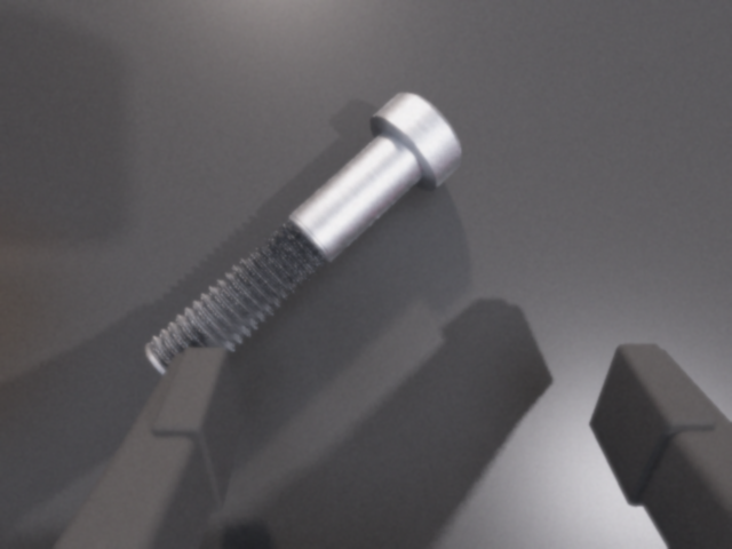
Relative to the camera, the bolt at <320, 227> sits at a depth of 9 cm.
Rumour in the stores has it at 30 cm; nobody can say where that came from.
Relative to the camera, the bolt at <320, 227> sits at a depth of 9 cm.
